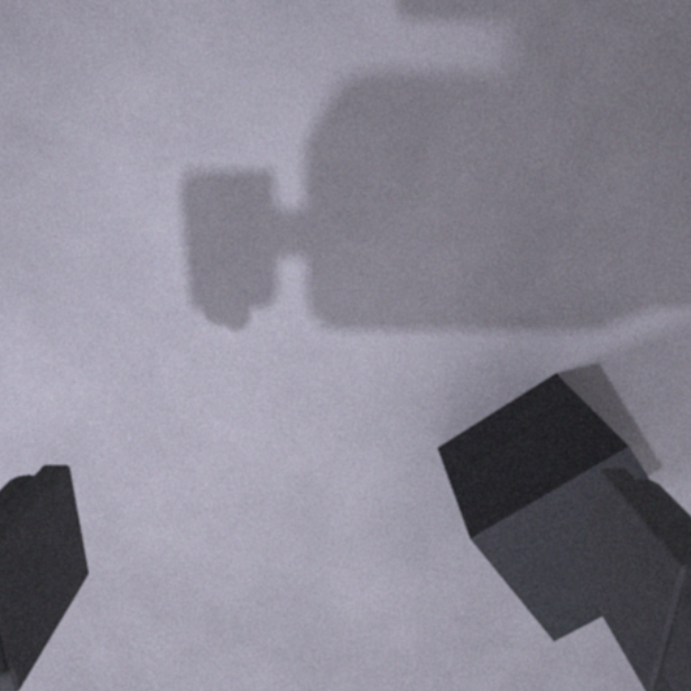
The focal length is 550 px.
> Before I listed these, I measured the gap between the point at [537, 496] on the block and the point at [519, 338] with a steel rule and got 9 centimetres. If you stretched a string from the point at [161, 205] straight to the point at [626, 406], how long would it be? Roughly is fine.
27 centimetres
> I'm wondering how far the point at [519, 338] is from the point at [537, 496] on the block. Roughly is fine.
9 centimetres
